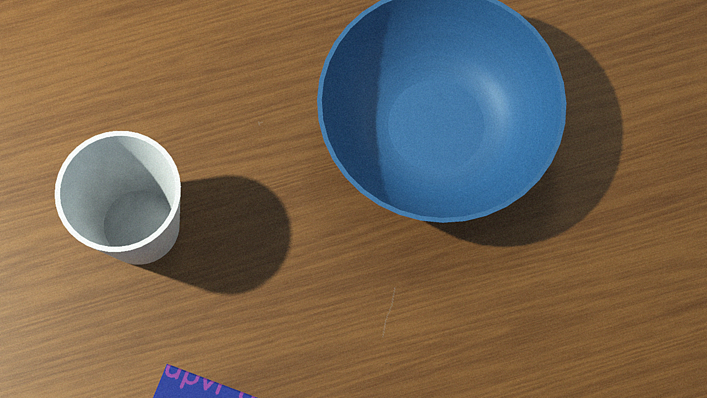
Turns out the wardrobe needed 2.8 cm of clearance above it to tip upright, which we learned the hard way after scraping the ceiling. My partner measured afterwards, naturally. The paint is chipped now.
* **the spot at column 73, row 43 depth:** 86.2 cm
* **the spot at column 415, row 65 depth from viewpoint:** 85.3 cm
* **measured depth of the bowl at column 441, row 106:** 84.8 cm
